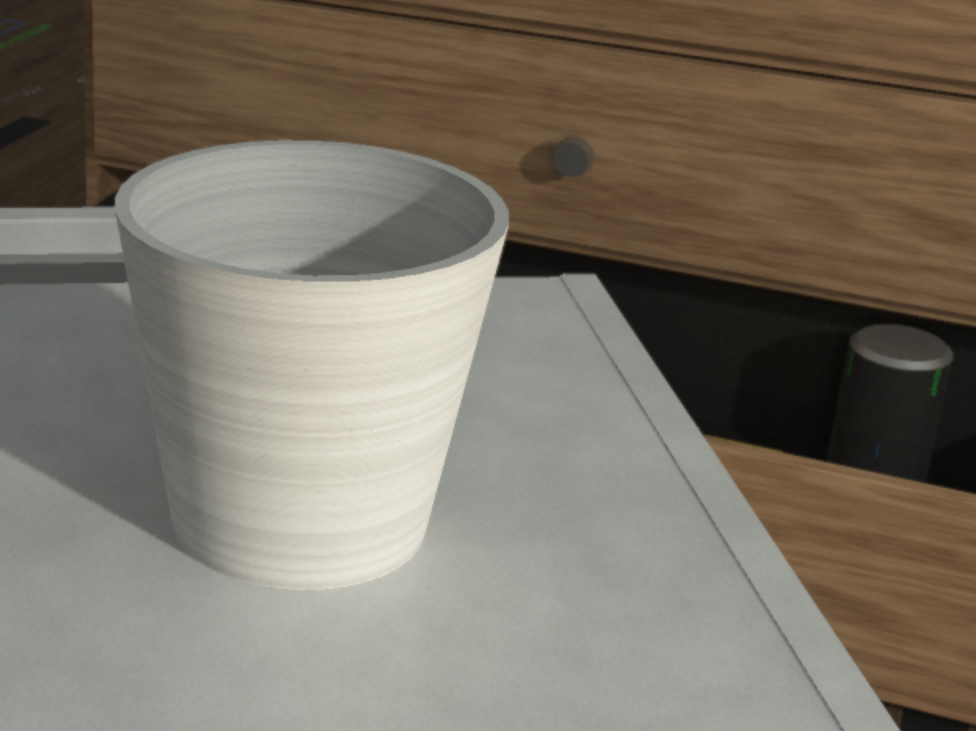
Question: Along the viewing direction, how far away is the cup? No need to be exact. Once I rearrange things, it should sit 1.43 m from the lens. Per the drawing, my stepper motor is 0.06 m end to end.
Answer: Depth: 0.34 m.

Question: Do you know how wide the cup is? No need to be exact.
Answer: Close to 0.07 m.

